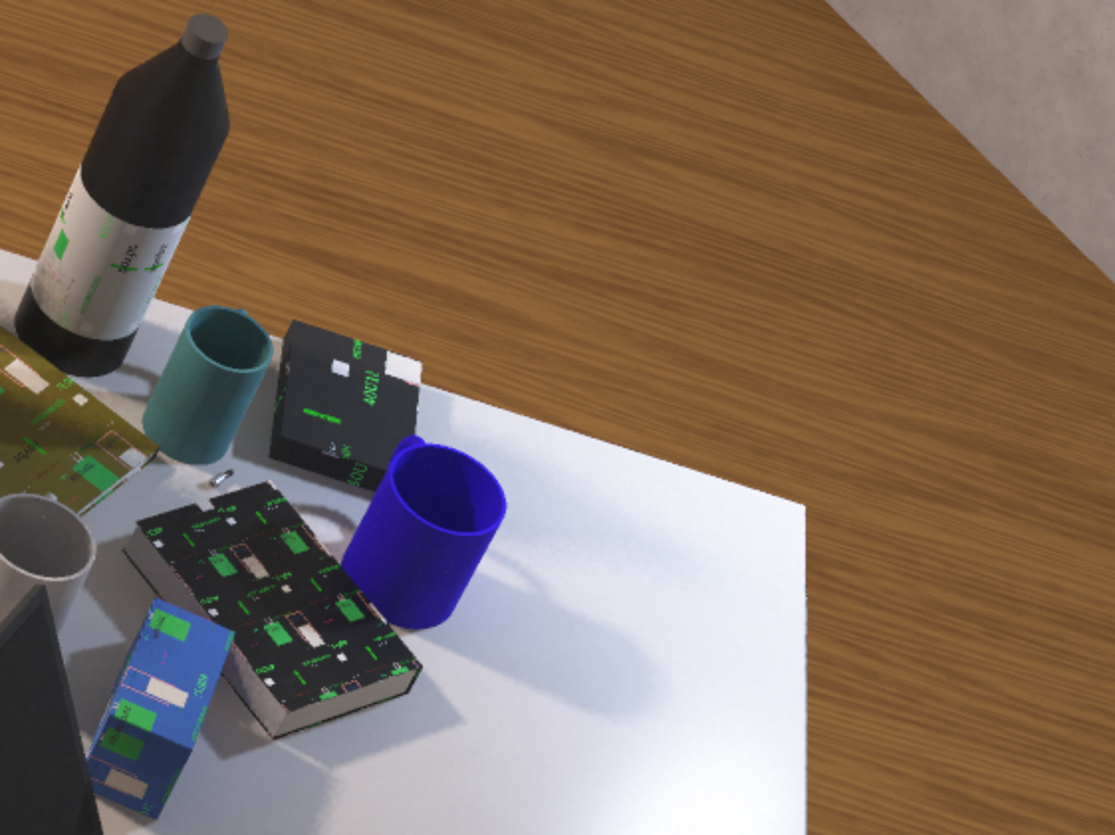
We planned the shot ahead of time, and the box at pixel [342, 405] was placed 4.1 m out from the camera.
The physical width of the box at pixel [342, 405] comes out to 0.11 m.
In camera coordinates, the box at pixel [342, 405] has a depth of 4.1 m.
